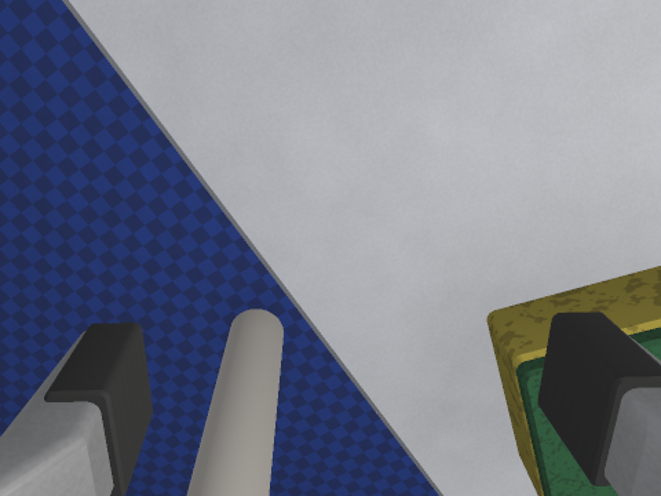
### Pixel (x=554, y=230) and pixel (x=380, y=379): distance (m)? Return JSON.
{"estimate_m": 0.069}

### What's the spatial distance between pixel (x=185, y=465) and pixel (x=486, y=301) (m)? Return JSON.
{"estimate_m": 1.013}

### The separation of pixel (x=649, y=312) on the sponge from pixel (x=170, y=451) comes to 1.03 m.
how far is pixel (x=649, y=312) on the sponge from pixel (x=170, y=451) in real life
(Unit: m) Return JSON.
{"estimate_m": 1.03}

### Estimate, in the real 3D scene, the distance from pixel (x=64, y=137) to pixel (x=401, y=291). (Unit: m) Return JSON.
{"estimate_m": 0.775}

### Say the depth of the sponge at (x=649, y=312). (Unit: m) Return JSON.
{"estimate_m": 0.148}

